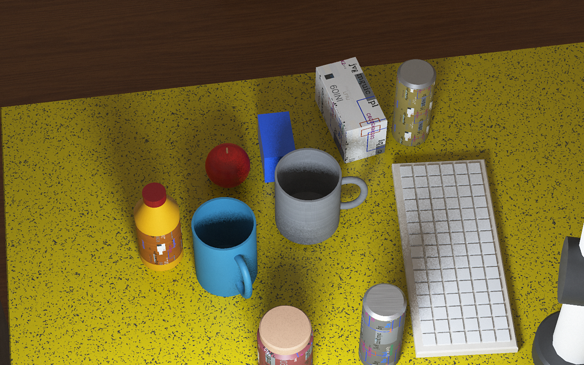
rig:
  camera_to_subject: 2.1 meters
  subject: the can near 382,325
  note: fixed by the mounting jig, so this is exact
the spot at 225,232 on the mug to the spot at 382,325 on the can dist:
0.35 meters
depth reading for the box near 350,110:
2.41 meters
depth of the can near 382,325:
2.1 meters
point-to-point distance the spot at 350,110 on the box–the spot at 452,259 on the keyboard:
0.31 meters
